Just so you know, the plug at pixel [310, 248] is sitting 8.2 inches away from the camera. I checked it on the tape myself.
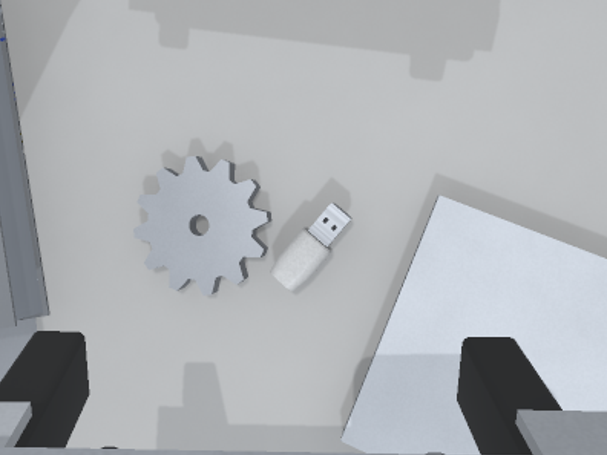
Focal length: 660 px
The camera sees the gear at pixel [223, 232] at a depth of 8.5 inches.
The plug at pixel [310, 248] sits 8.2 inches from the camera.
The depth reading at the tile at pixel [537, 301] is 8 inches.
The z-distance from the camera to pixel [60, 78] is 9.1 inches.
